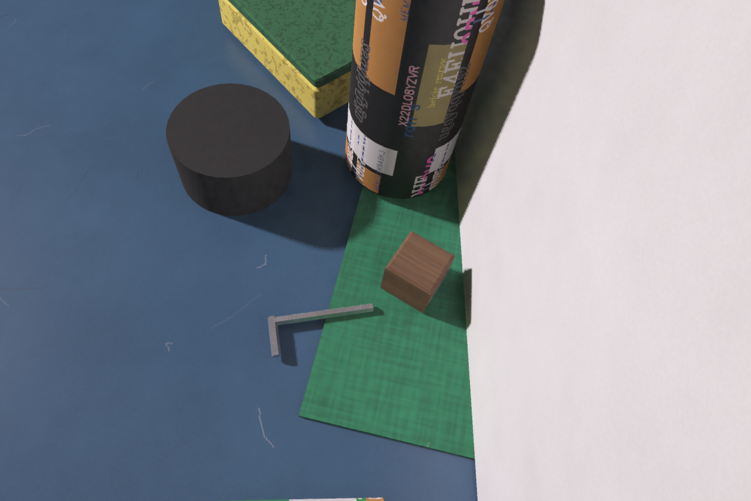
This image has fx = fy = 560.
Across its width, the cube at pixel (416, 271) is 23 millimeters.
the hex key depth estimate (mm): 241
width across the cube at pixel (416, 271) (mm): 23
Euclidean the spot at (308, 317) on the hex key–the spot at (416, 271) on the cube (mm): 51
